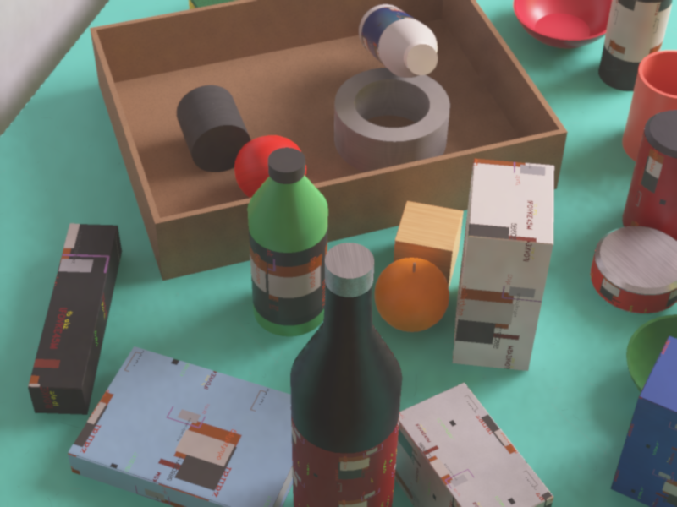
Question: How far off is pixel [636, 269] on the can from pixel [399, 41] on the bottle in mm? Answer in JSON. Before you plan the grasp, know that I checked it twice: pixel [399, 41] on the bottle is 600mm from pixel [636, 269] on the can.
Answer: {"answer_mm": 600}

